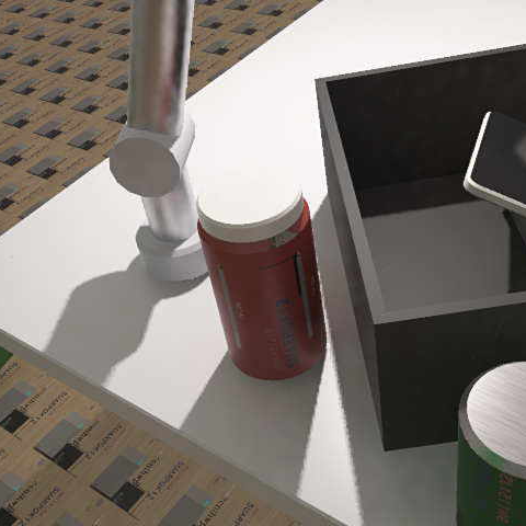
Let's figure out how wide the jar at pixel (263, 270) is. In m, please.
0.073 meters
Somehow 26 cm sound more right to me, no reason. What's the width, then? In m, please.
0.073 meters
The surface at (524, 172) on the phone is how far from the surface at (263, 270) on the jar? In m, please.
0.204 meters
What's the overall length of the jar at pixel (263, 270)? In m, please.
0.157 meters
